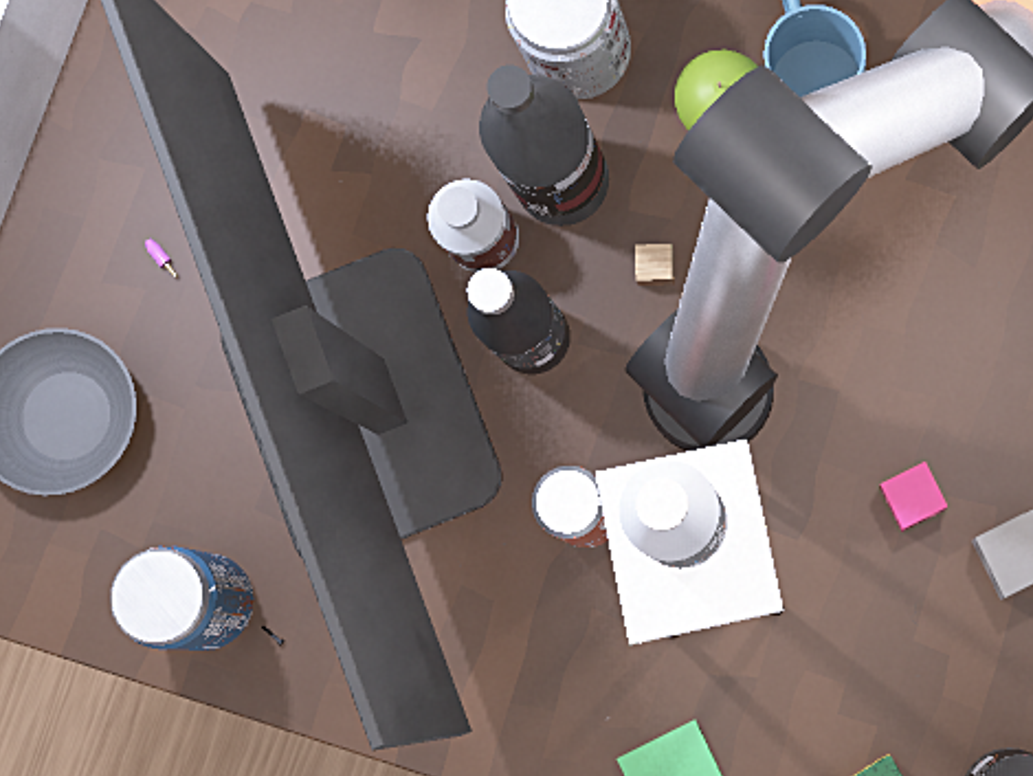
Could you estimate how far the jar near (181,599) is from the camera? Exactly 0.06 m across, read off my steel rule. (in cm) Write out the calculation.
Actual span: about 6.0 cm (given)
Endpoints: (181, 548), (181, 649)
Span in the image = 649 - 548 = 101 px
Focal length: about 2320 px
Depth = focal length * actual span / span in the image = 2320 * 6.0 / 101 = 137.8 cm
